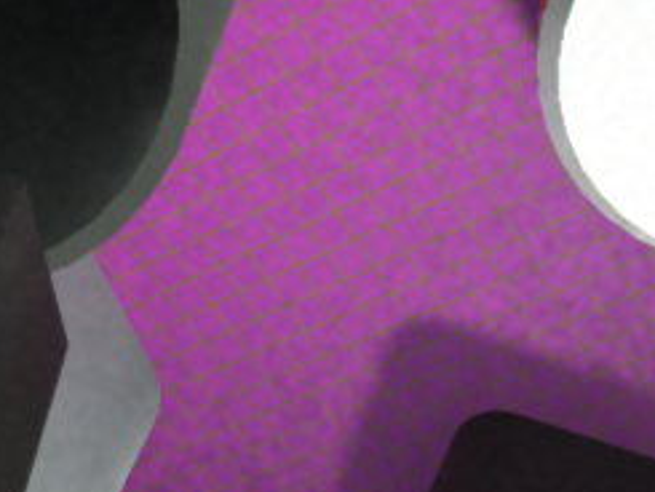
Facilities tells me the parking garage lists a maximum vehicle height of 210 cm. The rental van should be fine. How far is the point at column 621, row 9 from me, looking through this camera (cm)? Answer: 18.9
